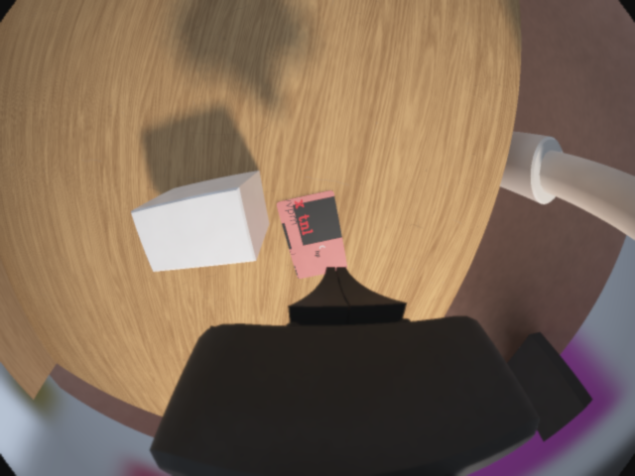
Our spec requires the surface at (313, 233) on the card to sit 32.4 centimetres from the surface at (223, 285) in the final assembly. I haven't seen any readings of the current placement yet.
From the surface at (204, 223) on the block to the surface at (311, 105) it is 12.9 centimetres.
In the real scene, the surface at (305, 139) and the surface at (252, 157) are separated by 4.9 centimetres, point to point.
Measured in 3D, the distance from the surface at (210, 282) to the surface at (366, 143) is 21.8 centimetres.
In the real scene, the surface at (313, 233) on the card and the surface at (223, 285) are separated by 11.8 centimetres, point to point.
